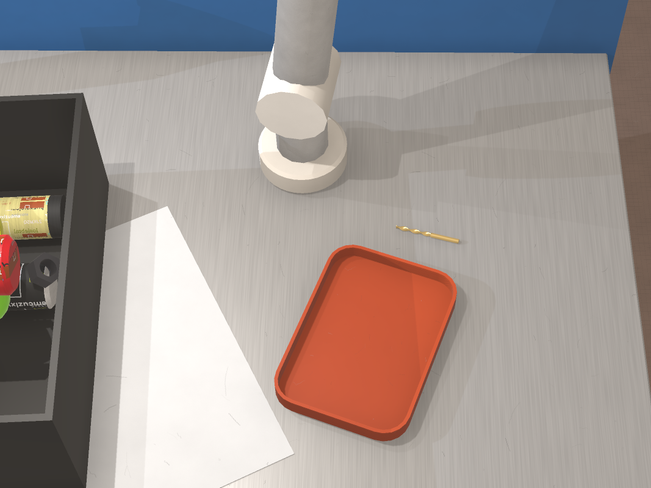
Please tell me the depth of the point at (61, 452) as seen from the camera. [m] 1.22 m.
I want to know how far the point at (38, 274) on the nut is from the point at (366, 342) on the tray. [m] 0.37 m.
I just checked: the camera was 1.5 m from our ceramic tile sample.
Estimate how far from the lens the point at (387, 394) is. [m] 1.35 m.
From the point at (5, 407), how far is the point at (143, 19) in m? 0.54 m.
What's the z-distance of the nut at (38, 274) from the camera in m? 1.36 m.
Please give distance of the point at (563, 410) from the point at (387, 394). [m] 0.19 m.
